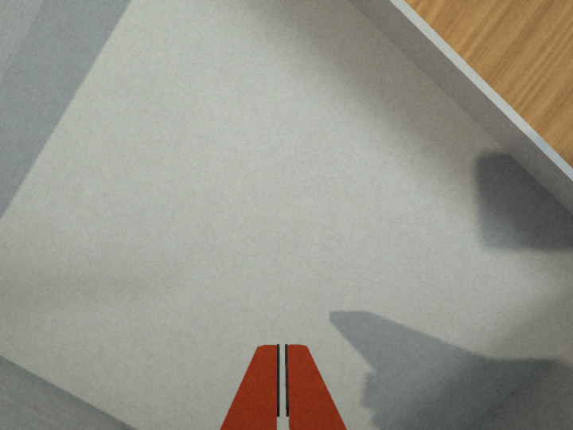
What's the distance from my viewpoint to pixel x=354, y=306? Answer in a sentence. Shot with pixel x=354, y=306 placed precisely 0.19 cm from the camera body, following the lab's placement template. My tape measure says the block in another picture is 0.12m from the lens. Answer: About 0.191m, going by the photo. Is 0.19 cm a typo?
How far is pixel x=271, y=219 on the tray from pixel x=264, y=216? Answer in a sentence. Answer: It comes to 0.003m.
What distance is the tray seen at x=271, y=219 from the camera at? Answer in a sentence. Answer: It's about 0.175m away.
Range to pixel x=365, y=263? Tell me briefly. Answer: 0.182m from the camera.
